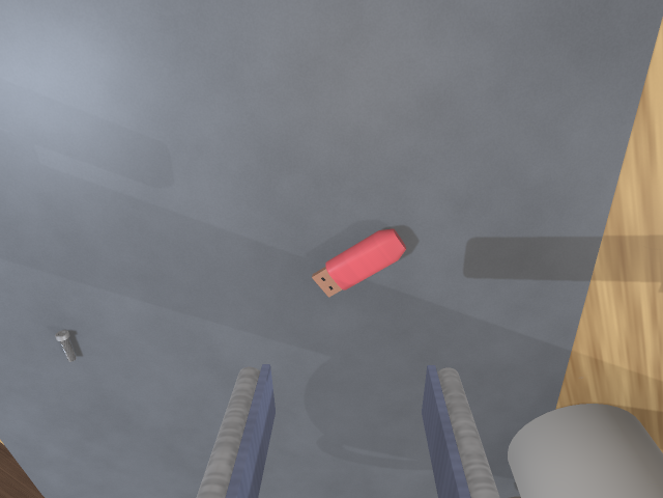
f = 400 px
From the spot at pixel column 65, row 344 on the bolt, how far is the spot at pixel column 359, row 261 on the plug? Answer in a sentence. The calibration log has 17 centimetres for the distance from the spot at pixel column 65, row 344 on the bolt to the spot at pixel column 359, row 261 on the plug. A straight line from the spot at pixel column 65, row 344 on the bolt to the spot at pixel column 359, row 261 on the plug would be 17 centimetres long.
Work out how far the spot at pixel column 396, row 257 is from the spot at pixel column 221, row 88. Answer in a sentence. The straight-line distance between the spot at pixel column 396, row 257 and the spot at pixel column 221, row 88 is 10.1 centimetres.
